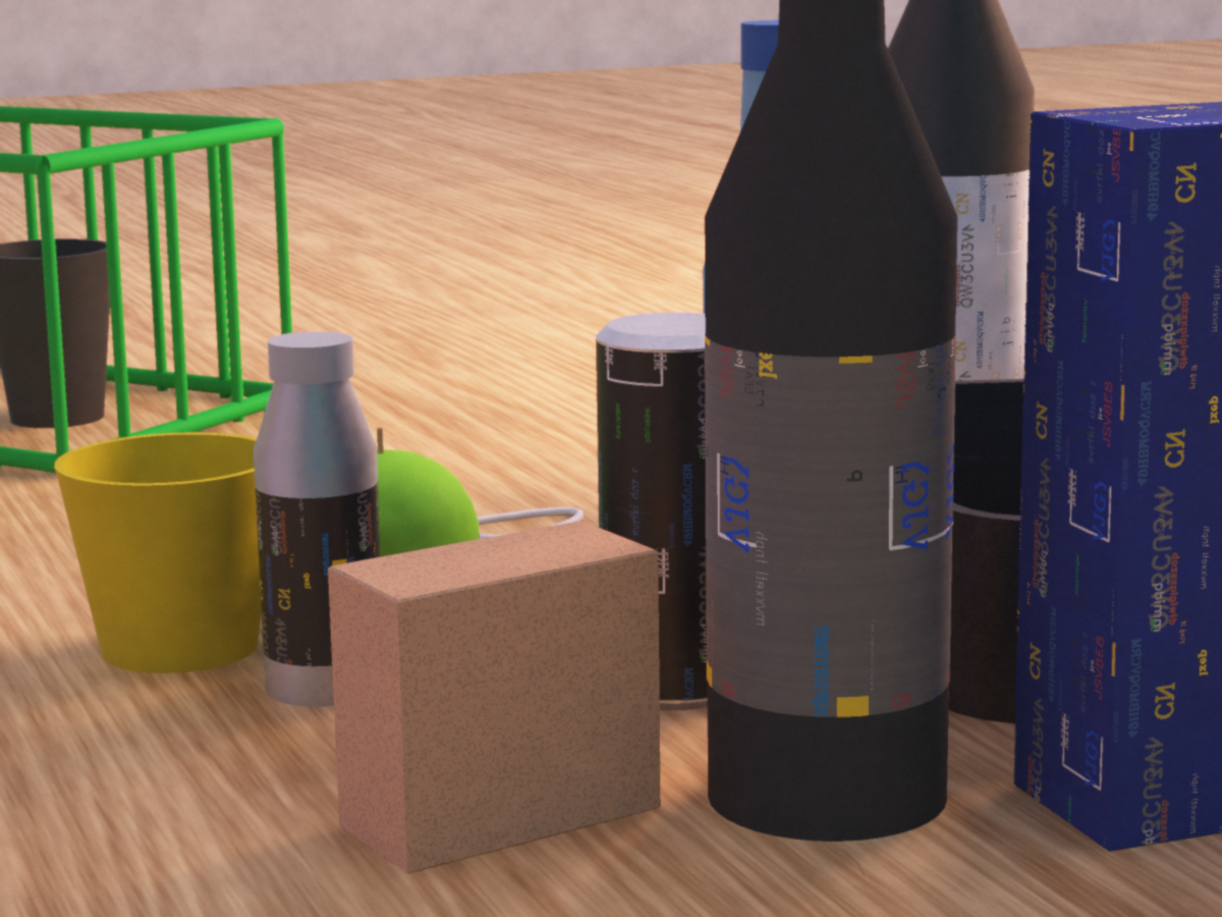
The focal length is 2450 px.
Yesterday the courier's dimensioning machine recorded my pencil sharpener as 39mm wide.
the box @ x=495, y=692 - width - 100mm
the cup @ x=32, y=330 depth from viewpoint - 1297mm
